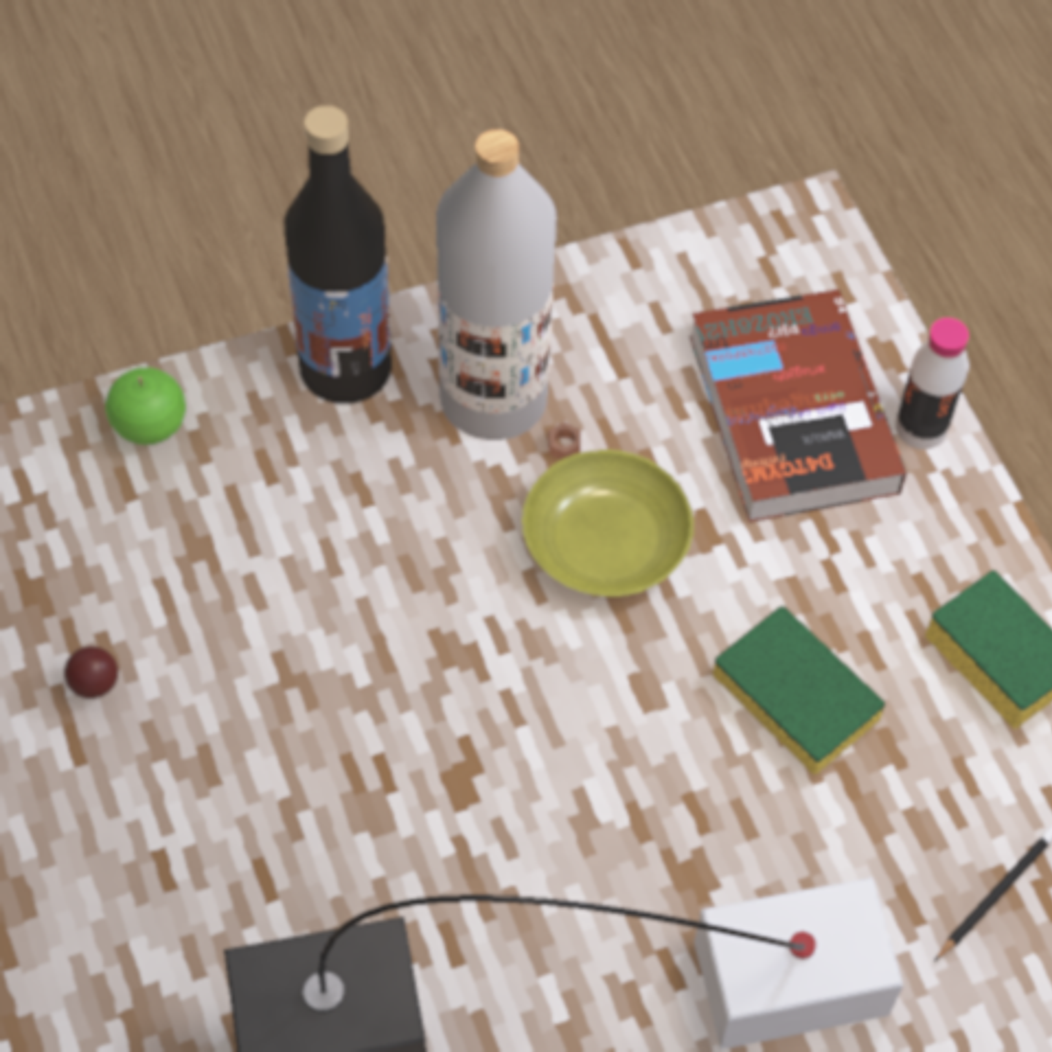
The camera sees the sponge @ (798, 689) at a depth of 1.75 meters.
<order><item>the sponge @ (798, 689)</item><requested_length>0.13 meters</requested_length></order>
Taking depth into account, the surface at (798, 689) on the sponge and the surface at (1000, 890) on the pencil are 0.21 meters apart.
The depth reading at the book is 1.88 meters.
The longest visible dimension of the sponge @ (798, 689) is 0.12 meters.
